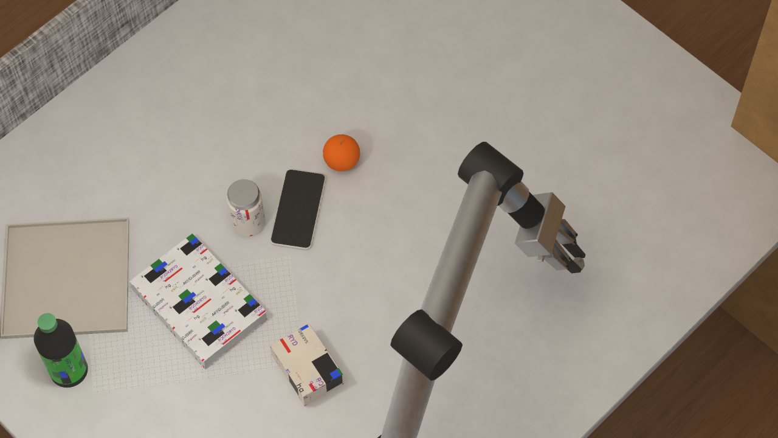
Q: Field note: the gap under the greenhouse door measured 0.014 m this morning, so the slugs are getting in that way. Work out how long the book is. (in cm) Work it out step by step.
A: Distance ≈ 295.2 cm
Endpoints: (160, 258), (237, 343)
Span in the image = √((237 - 160)² + (343 - 258)²) = 115 px
Focal length ≈ 1690 px
Actual span = distance × span in the image / focal length = 295.2 × 115 / 1690 = 20.1 cm
